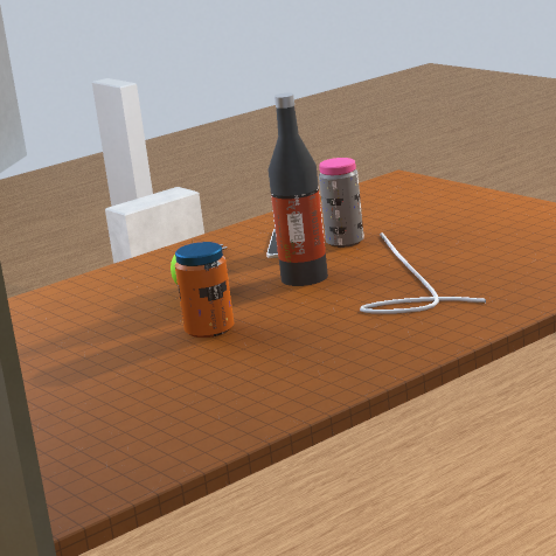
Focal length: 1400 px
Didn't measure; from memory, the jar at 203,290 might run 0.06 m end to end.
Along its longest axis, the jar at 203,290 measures 0.14 m.
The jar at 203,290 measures 0.07 m across.
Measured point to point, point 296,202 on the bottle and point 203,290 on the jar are 0.24 m apart.
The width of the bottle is 0.07 m.
